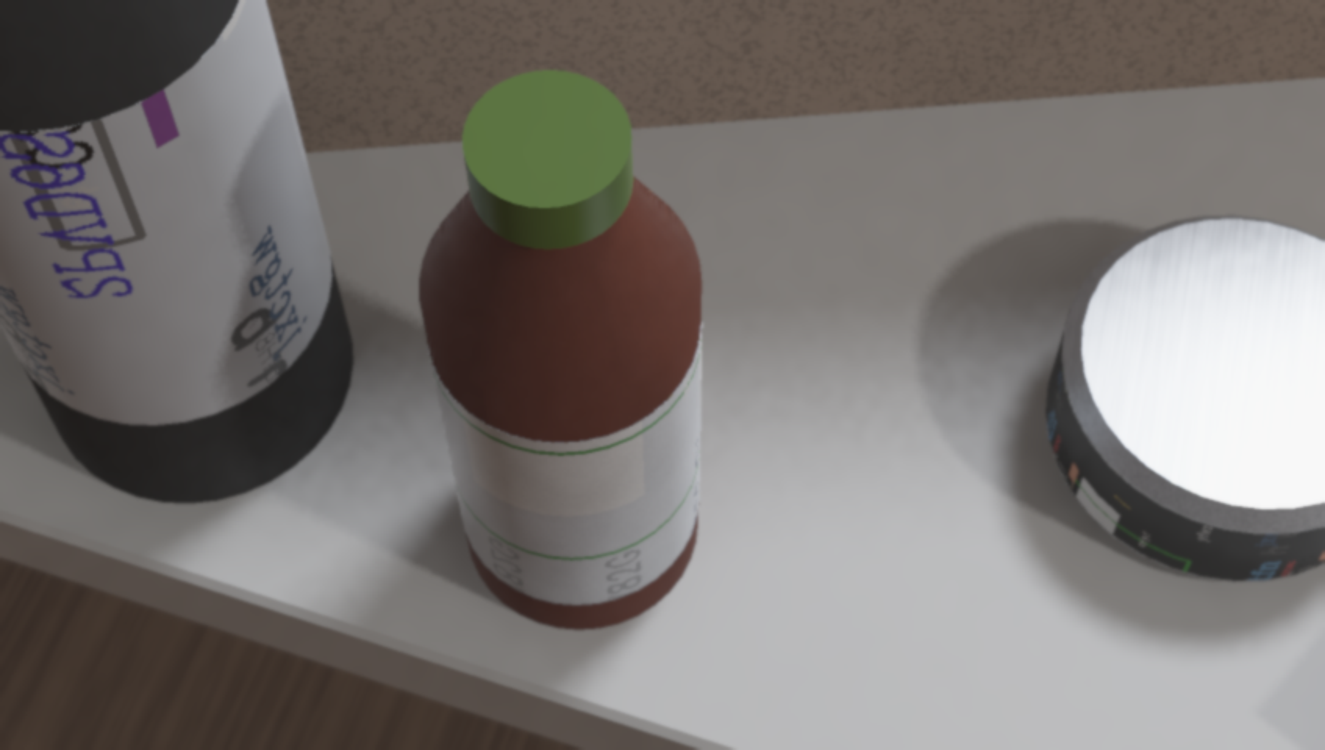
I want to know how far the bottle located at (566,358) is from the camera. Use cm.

Around 40.2 centimeters.

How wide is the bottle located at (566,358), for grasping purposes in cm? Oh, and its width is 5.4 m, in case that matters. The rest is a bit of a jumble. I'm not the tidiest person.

I think there's been a mix-up: it looks like 5.4 centimeters, not 5.4 m.

